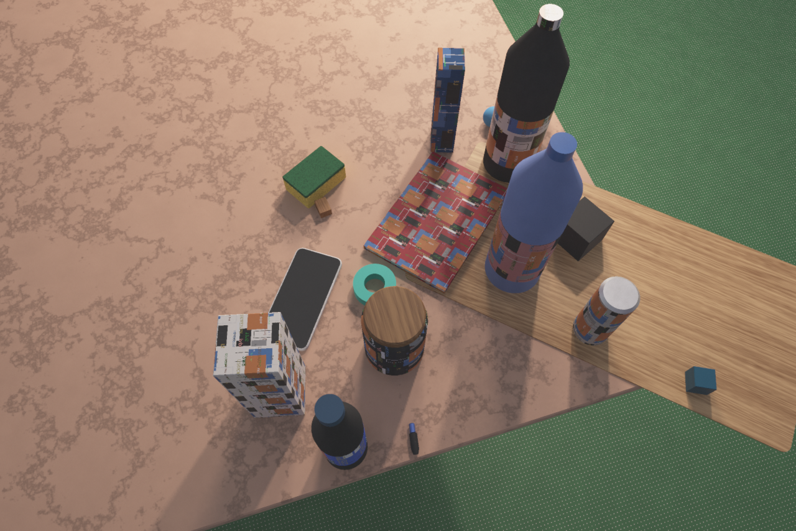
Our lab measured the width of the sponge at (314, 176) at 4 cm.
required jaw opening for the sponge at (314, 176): 4 cm
